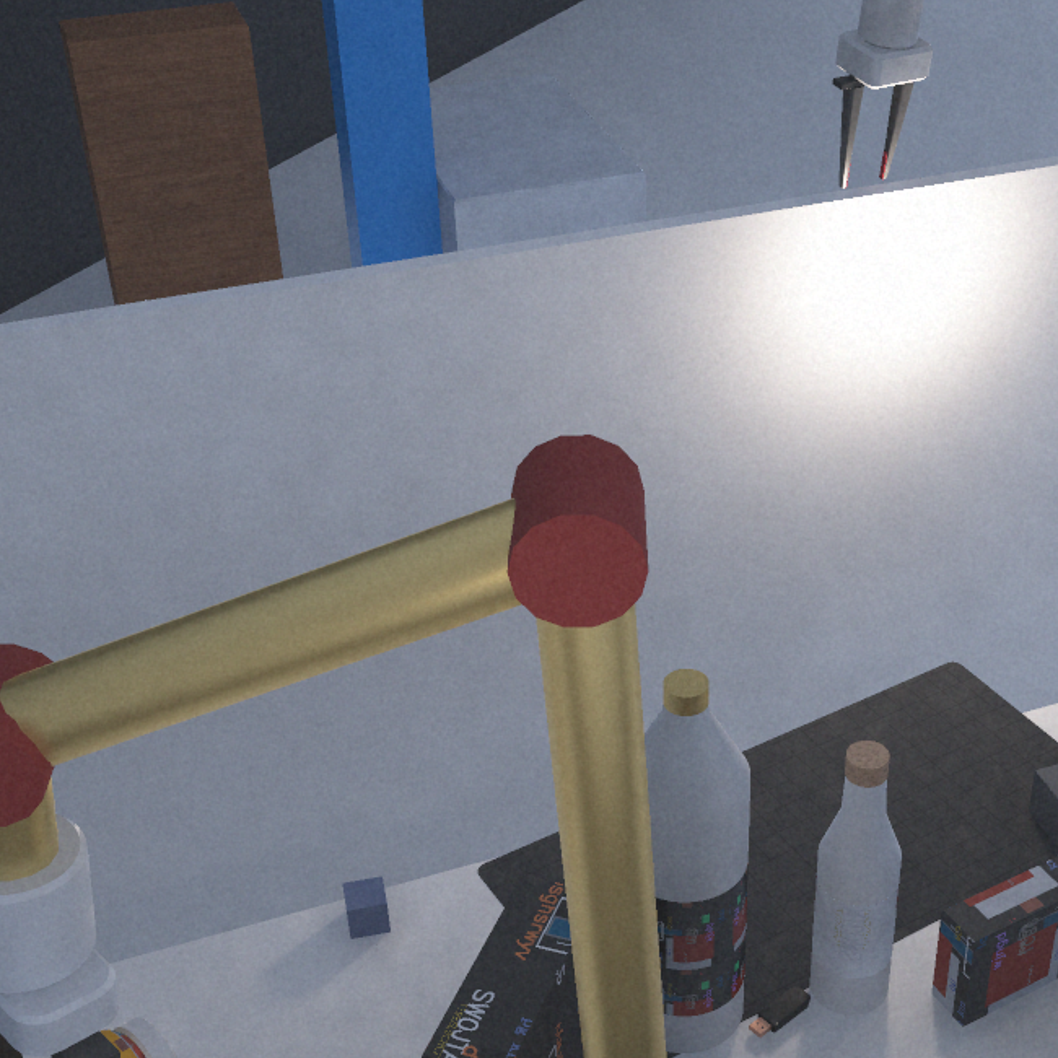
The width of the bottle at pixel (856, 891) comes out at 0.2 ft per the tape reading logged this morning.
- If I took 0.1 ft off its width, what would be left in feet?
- It works out to 0.1 ft.
